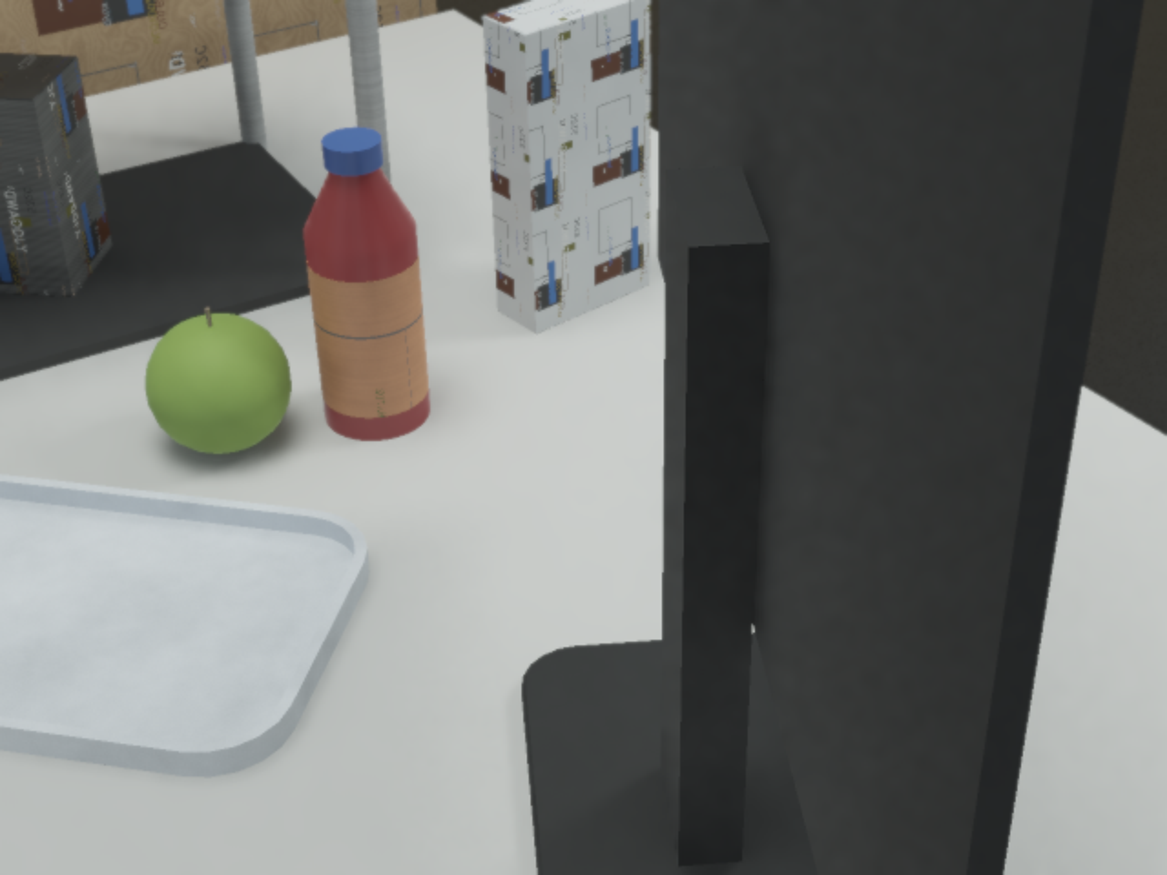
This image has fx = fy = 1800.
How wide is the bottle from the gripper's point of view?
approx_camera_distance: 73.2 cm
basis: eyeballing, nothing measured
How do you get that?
Distance from the camera ~ 92.9 cm
Endpoints: (311, 290), (420, 277)
Size in pixels = sqrt((420 - 311)**2 + (290 - 277)**2) = 110 px
Actual size = distance from the camera * size in pixels / focal length = 92.9 * 110 / 1800 = 5.7 cm
